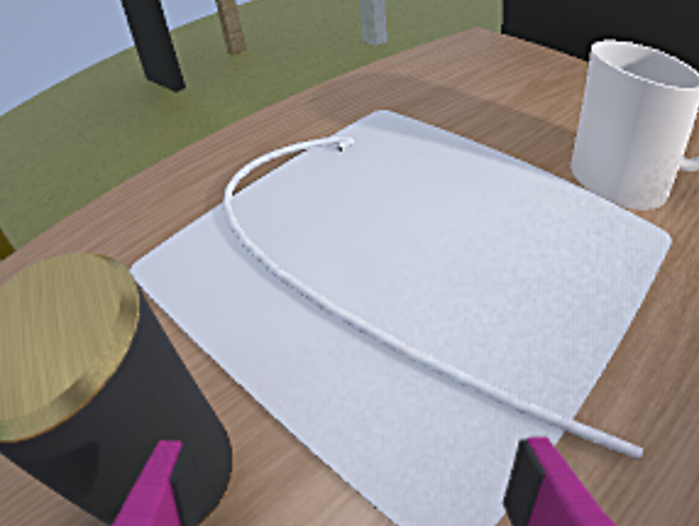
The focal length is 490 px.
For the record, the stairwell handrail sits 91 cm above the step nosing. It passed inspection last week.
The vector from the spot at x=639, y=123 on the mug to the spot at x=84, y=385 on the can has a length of 32.5 cm.
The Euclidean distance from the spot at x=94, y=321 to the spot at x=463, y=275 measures 20.2 cm.
